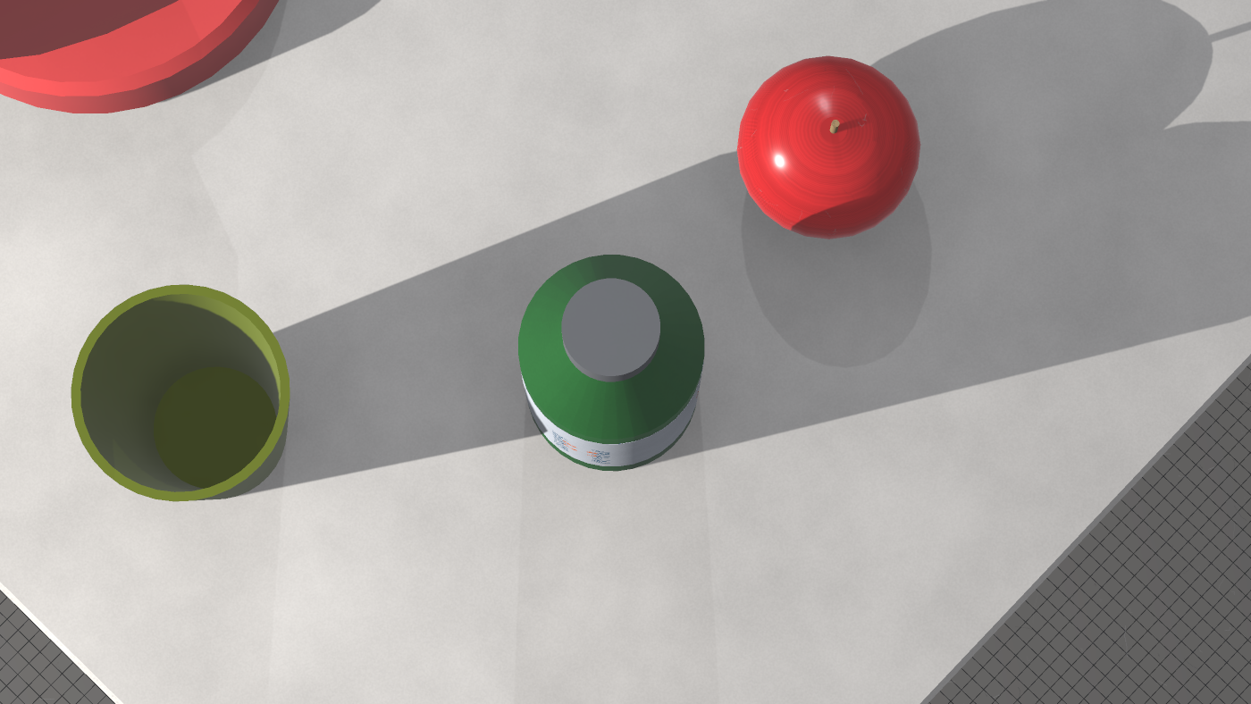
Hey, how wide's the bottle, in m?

~0.057 m

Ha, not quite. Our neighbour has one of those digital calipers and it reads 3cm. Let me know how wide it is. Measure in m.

0.03 m

